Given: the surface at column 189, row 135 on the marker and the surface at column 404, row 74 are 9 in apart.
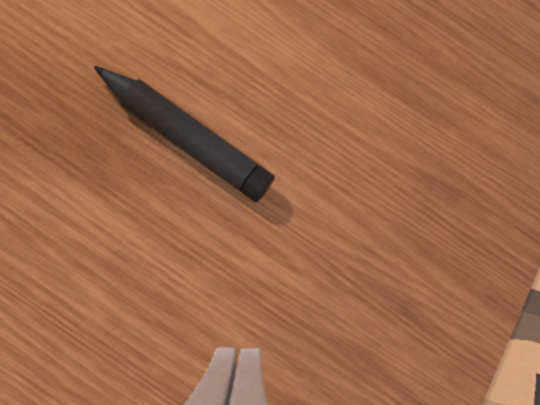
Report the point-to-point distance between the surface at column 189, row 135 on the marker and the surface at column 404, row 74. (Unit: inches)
9 in

